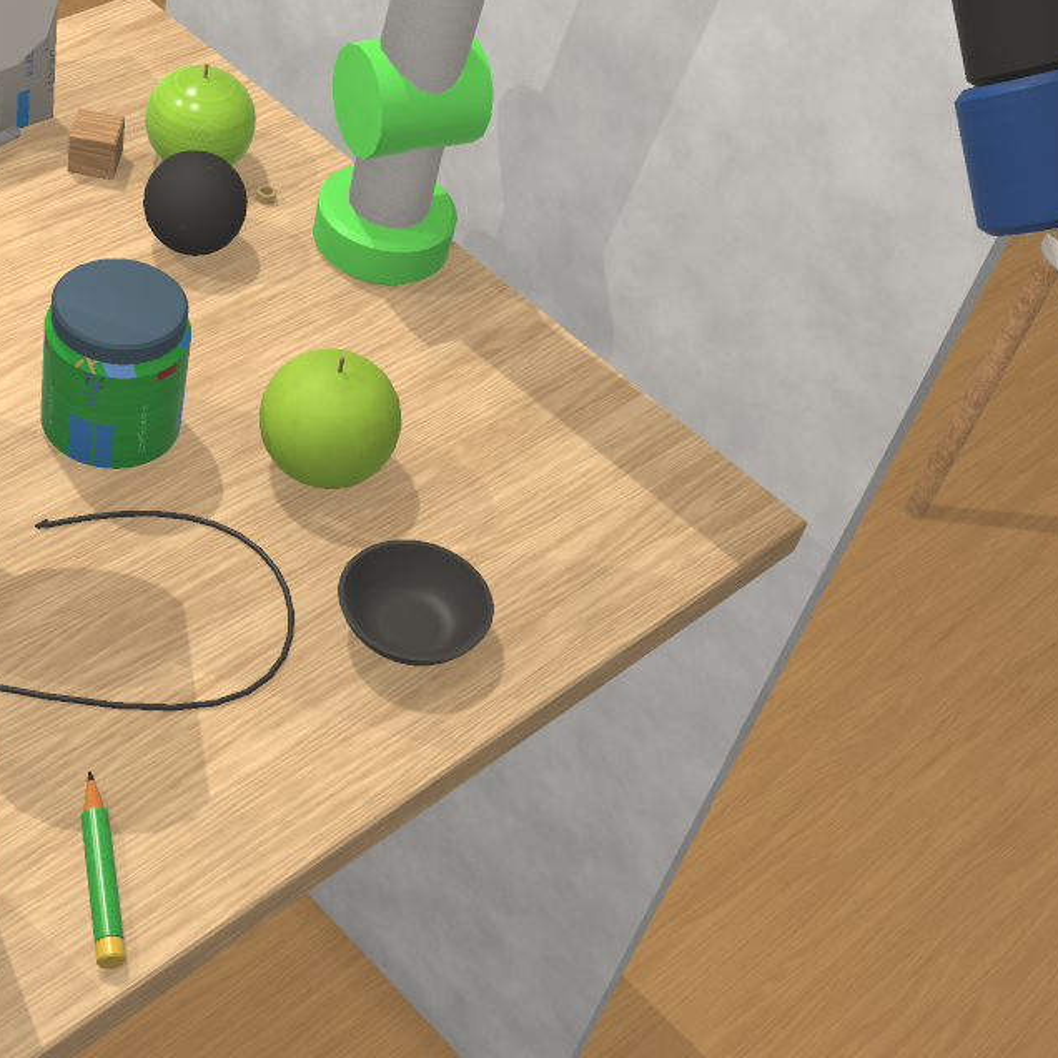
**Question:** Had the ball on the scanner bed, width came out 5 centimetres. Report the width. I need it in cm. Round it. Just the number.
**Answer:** 5

